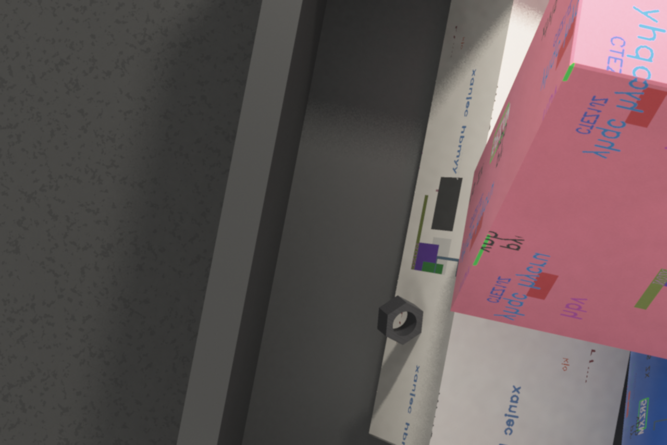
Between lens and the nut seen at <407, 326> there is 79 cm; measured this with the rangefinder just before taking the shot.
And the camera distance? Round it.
That's 79 cm.
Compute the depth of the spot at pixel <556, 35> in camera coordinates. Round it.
Depth: 58 cm.
